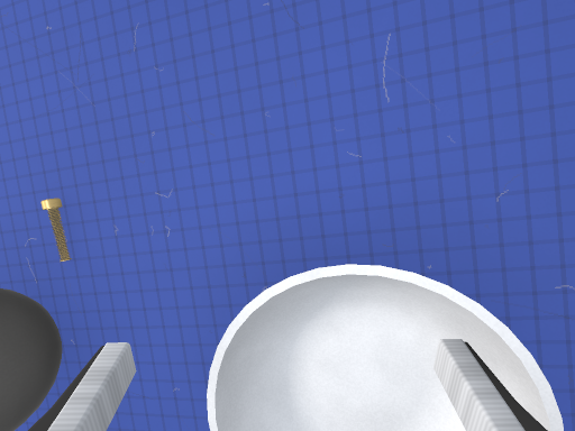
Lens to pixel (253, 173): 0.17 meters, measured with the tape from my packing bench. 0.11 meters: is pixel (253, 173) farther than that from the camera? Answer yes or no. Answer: yes
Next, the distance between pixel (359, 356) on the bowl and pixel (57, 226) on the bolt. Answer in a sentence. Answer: A straight line from pixel (359, 356) on the bowl to pixel (57, 226) on the bolt would be 0.19 meters long.
